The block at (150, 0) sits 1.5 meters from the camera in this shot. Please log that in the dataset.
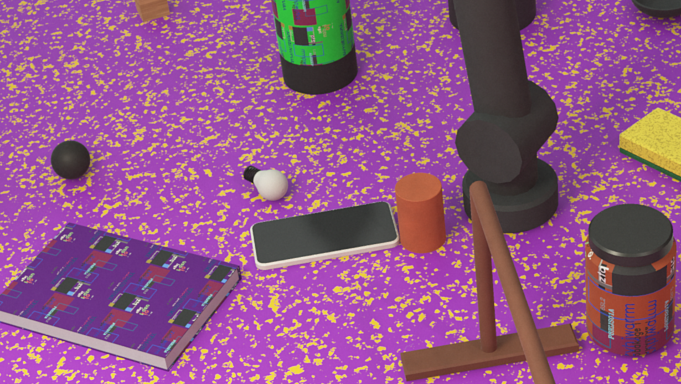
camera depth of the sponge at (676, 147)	1.24 meters
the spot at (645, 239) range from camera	1.04 meters
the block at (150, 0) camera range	1.5 meters
